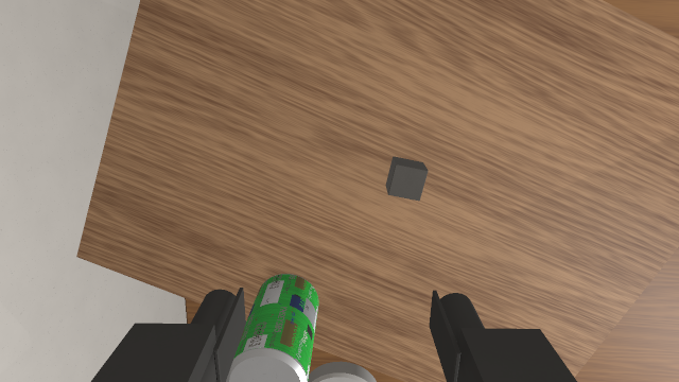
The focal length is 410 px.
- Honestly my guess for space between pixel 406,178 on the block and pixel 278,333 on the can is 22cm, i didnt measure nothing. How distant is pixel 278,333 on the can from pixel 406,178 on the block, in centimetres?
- 17.1 centimetres.
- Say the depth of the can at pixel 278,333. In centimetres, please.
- 33.7 centimetres.
